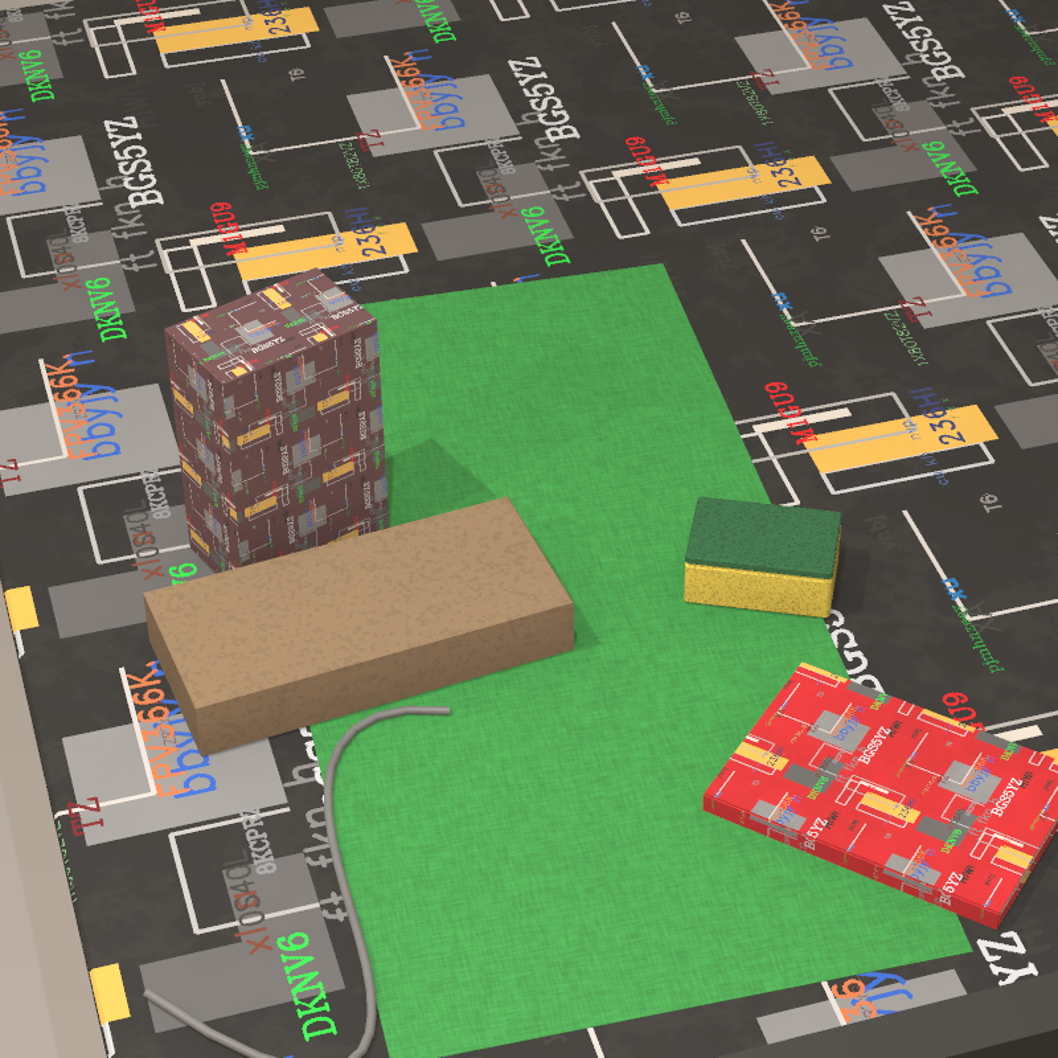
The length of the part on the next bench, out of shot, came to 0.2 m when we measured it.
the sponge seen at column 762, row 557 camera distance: 1.62 m
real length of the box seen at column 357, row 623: 0.22 m
